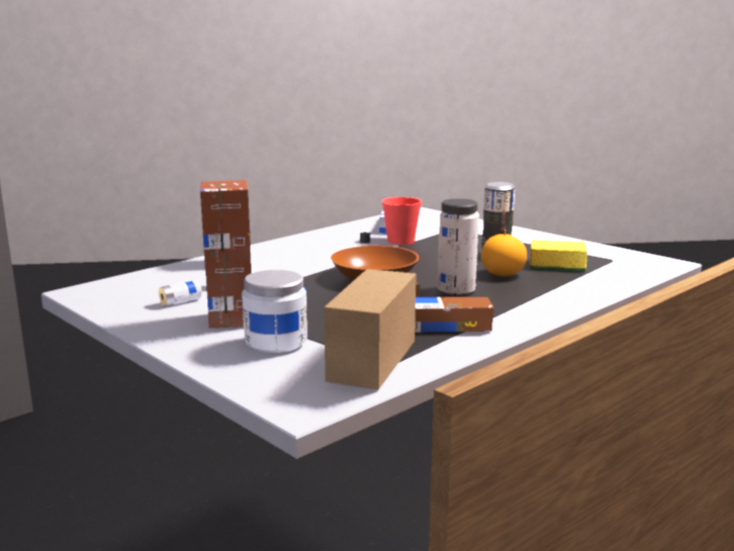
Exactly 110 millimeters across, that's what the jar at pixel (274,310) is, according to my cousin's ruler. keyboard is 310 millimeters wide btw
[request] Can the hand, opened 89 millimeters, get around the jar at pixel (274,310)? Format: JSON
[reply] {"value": false}
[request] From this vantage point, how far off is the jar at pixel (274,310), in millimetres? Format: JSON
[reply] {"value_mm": 1401}
